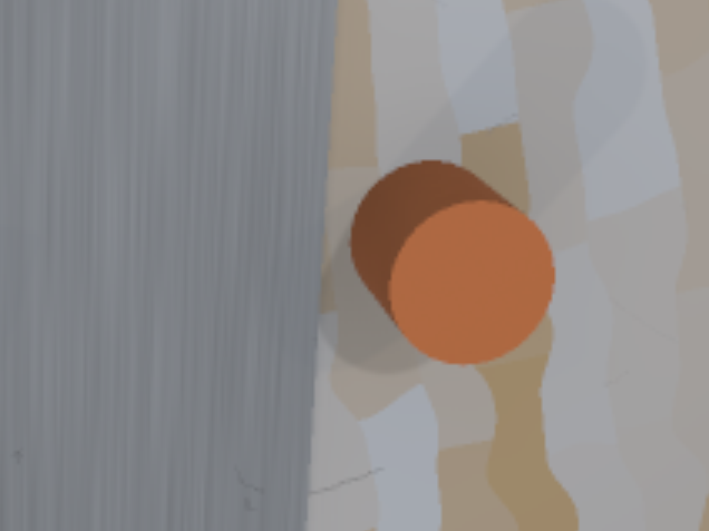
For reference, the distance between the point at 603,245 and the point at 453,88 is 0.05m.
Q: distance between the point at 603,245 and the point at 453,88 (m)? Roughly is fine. 0.05m
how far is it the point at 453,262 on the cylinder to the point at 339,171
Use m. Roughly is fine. 0.04m
